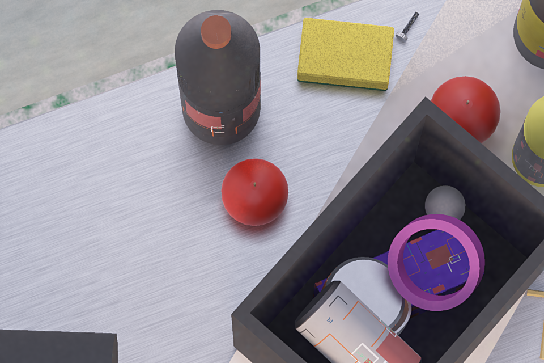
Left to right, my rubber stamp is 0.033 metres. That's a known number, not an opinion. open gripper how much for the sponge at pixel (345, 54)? Just about 0.07 metres.
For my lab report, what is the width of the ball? Looks like 0.04 metres.
